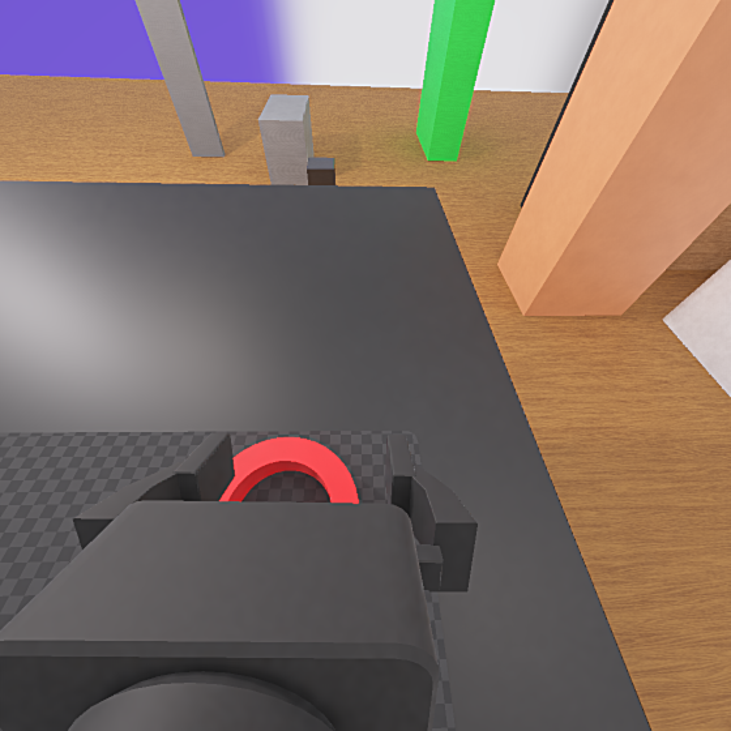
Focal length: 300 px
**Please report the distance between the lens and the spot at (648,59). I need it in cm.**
Roughly 71.8 cm.

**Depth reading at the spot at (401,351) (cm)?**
33.7 cm or so.

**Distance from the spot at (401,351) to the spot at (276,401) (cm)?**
It's about 14.3 cm.

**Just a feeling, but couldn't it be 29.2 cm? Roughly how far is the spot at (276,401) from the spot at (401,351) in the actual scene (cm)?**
The distance is about 14.3 cm.

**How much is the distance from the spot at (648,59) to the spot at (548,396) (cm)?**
88.5 cm or so.

